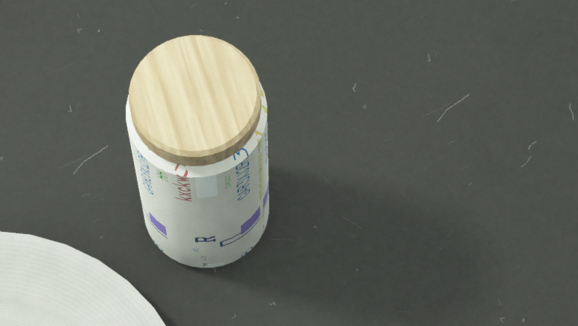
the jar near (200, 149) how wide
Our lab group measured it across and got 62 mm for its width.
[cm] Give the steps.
True span ≈ 6.2 cm (your figure)
So the width is 6.2 cm.
